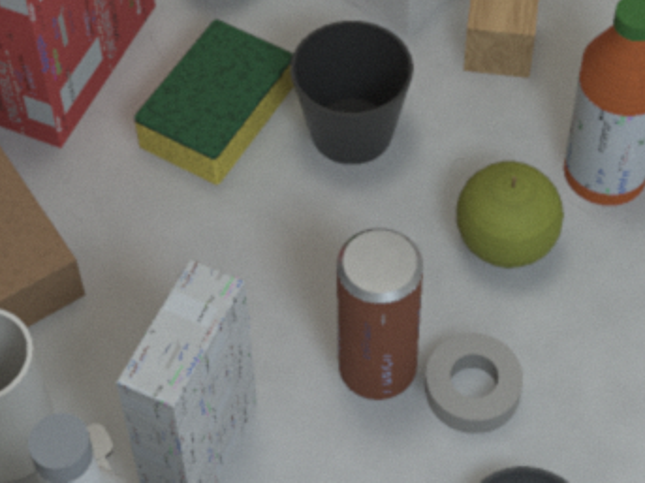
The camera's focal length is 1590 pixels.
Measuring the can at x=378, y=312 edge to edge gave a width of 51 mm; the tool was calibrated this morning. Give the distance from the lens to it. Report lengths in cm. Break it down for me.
Actual size ~ 5.1 cm, as given
Endpoints: (337, 313), (420, 313)
Size in the image = 420 - 337 = 83 px
Depth = focal length * actual size / size in the image = 1590 * 5.1 / 83 = 97.7 cm
